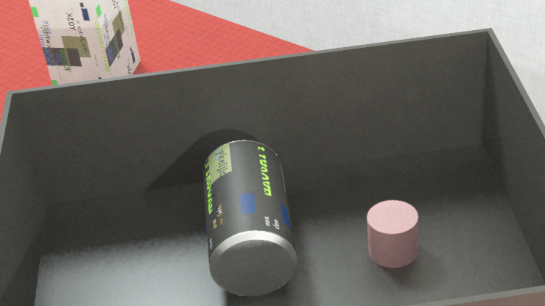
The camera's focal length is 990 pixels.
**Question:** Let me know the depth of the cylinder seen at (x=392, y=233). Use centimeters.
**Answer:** 75.2cm

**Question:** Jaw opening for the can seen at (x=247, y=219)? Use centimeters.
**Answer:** 6.3cm

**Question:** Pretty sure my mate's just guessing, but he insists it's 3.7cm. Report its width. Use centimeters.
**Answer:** 6.3cm

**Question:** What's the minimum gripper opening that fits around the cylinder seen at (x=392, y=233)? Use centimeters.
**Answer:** 3.9cm

